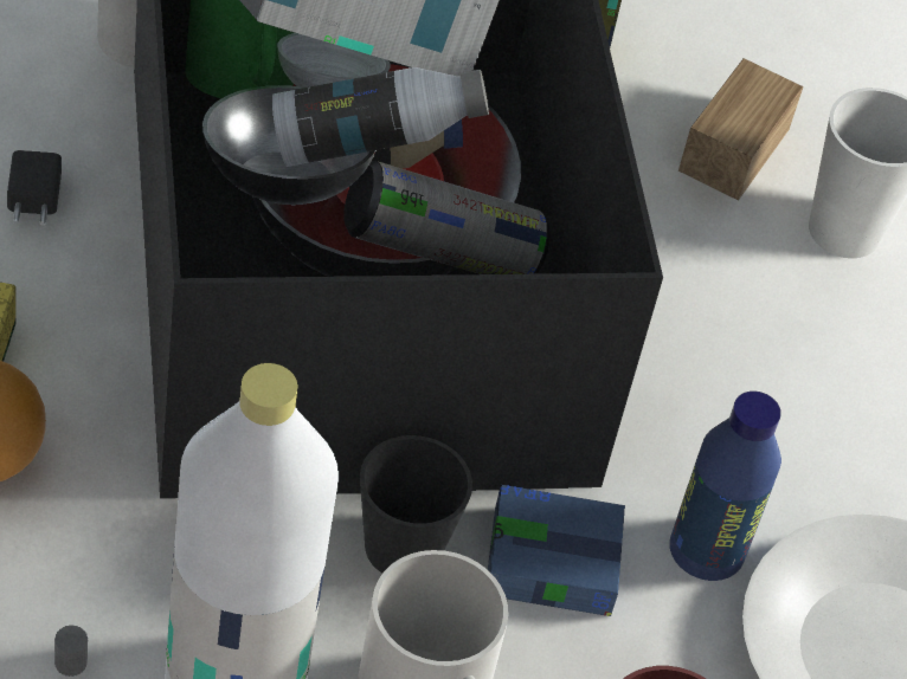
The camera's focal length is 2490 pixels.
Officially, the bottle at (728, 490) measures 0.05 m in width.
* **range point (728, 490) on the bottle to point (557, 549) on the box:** 0.12 m
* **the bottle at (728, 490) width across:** 0.05 m
